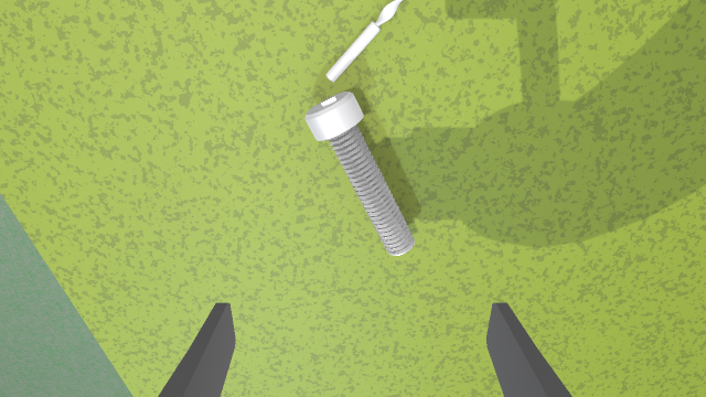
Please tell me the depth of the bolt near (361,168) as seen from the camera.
around 7.6 inches
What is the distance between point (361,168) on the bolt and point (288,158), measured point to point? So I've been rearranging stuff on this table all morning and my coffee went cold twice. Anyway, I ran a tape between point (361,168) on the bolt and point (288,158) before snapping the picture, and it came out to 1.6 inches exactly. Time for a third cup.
1.6 inches
